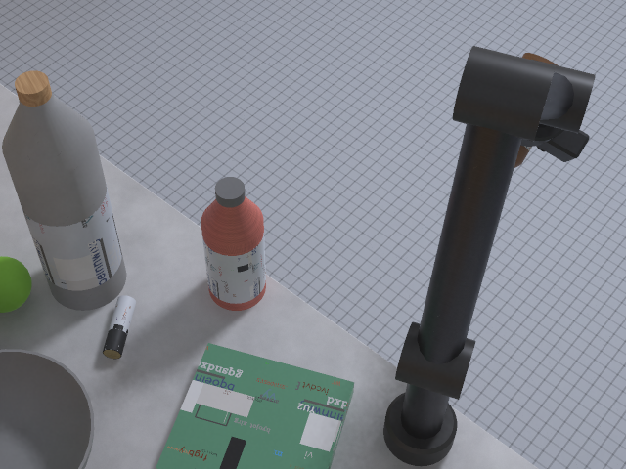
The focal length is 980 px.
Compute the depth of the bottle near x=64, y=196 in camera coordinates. 95.2cm.
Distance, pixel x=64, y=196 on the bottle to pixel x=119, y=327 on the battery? It comes to 18.5cm.
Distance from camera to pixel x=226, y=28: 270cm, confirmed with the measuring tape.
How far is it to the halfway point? That would be 135cm.
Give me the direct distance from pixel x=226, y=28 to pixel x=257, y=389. 183.2cm
